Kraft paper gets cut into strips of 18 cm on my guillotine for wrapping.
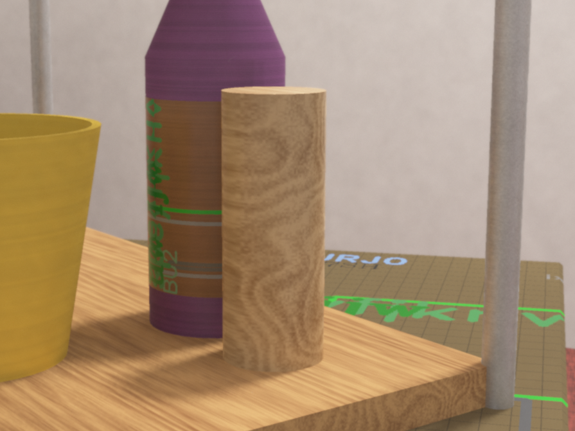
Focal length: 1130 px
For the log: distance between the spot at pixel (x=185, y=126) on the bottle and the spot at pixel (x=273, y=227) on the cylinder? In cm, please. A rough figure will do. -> 6 cm
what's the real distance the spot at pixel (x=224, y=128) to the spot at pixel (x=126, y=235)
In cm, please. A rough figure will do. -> 280 cm
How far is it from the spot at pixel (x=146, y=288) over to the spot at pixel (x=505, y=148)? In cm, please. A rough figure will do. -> 18 cm
